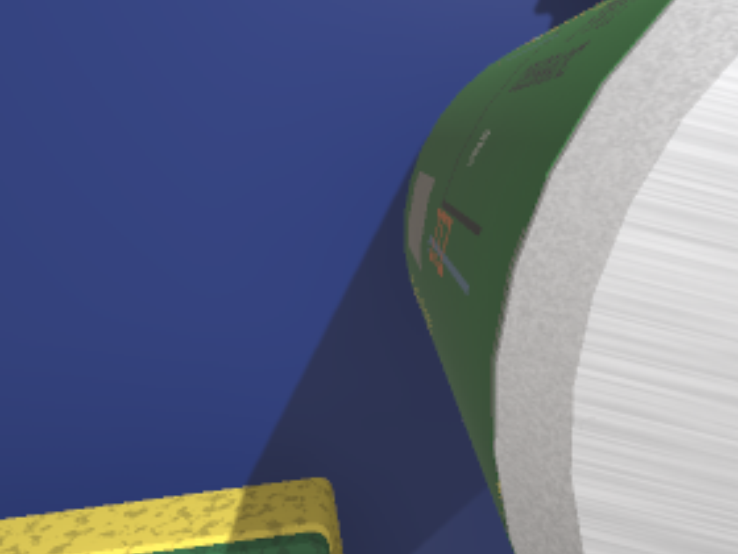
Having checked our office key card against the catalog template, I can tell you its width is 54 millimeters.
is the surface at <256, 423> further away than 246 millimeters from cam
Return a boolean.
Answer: False
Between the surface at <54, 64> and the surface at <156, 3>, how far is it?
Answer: 23 millimeters
